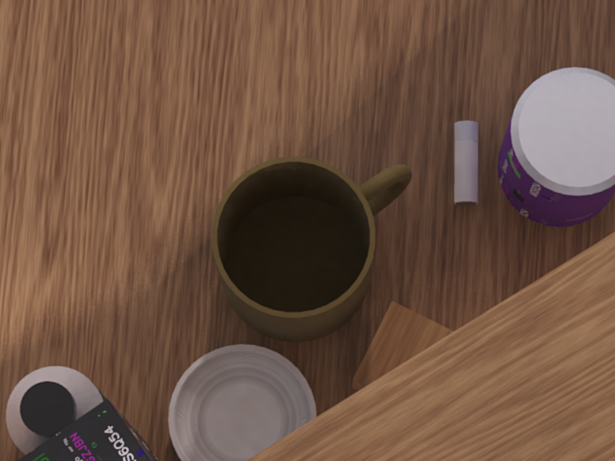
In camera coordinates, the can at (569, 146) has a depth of 1.29 metres.
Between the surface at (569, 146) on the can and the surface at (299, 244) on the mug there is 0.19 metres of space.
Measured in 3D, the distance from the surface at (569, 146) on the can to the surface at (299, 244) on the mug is 0.19 metres.
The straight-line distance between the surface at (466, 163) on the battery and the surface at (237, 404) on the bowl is 0.2 metres.
